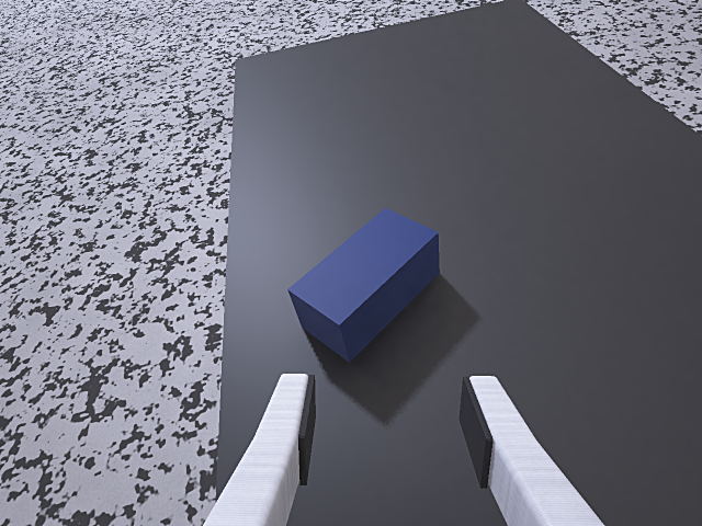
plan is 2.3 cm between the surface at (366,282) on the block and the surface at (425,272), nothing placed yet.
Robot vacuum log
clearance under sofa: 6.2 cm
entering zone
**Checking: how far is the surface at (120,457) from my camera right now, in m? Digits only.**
0.153

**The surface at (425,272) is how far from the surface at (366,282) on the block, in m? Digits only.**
0.028

